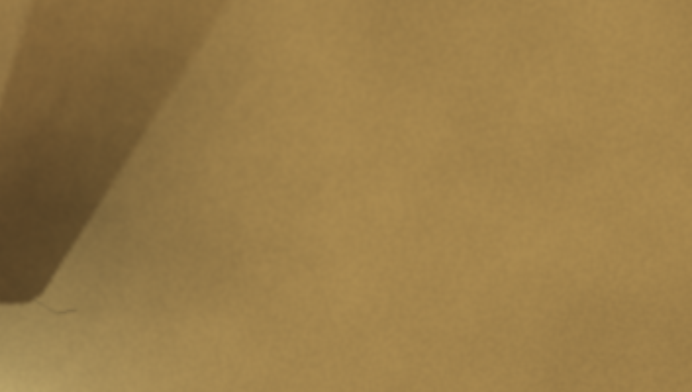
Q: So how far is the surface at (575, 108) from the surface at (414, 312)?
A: They're about 41 millimeters apart.
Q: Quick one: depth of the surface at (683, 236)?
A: The depth is 134 millimeters.
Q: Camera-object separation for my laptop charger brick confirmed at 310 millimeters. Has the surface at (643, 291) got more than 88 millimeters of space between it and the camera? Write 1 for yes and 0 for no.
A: 1
